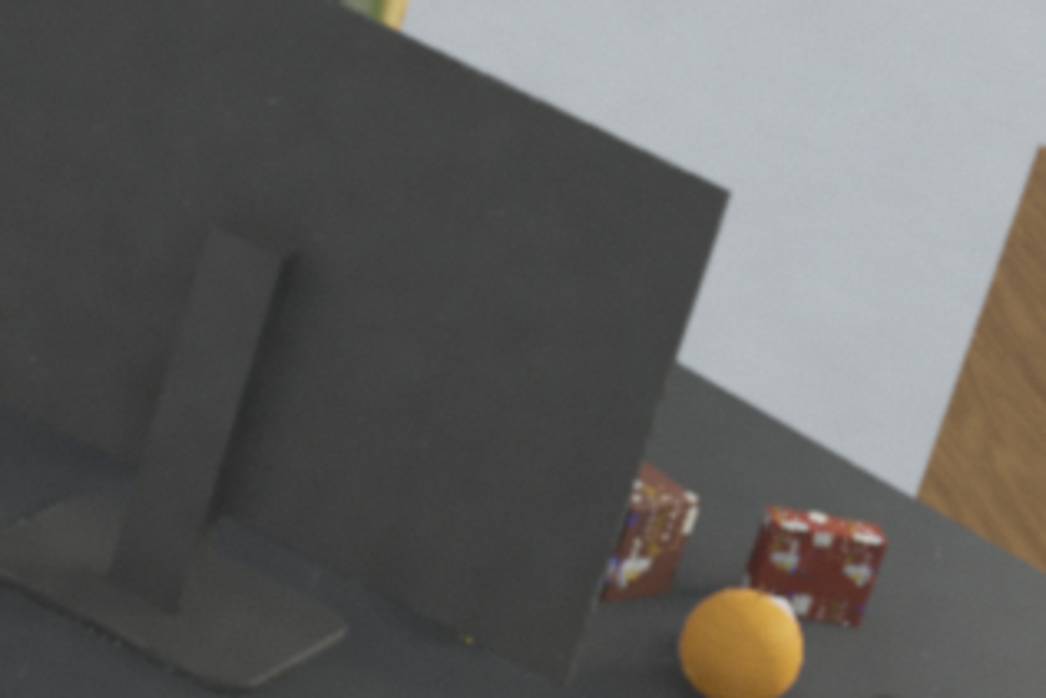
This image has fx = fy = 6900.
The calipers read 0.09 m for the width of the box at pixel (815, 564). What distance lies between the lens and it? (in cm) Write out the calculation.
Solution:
True size ≈ 9.0 cm (your figure)
Edges: (757, 545), (873, 584)
Size in pixels = √((873 - 757)² + (584 - 545)²) = 122 px
Distance = focal length · true size / size in pixels = 6900 · 9.0 / 122 = 509.0 cm
